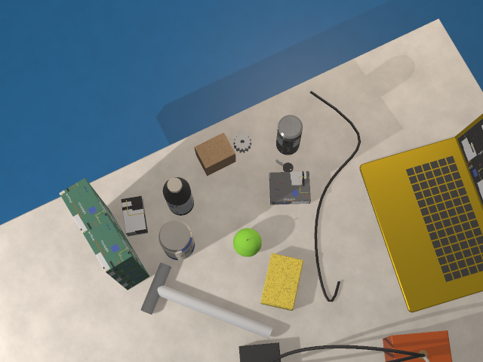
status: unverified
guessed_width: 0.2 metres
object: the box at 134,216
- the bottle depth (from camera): 1.73 metres
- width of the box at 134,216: 0.05 metres
